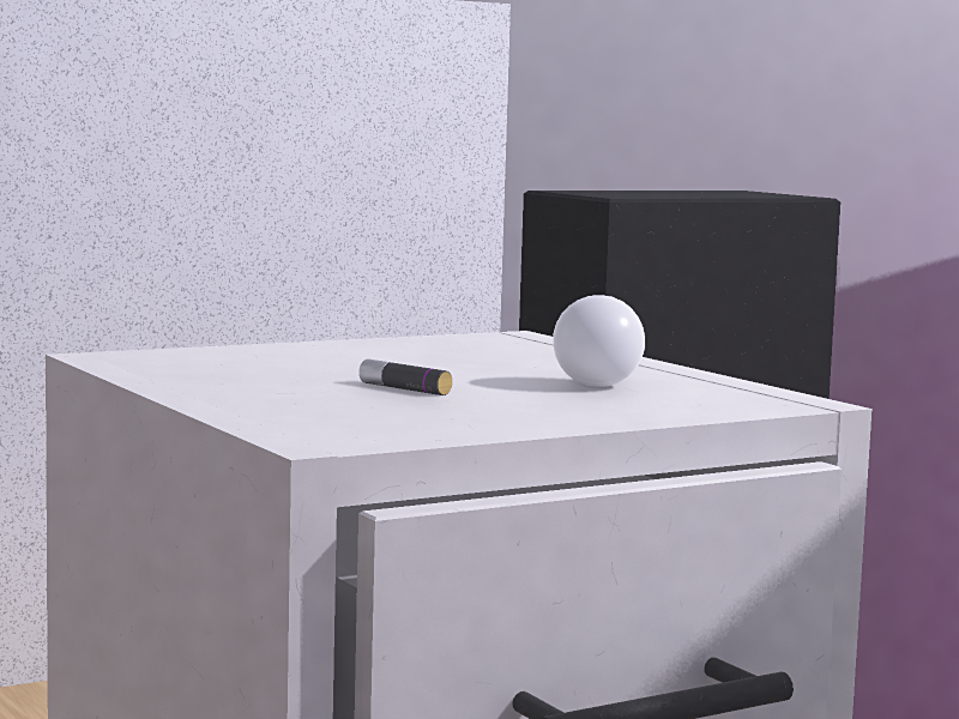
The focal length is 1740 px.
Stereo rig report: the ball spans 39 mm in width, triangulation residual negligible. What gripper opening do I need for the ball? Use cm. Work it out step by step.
Physical size ~ 3.9 cm (from the question)
Answer: 3.9 cm
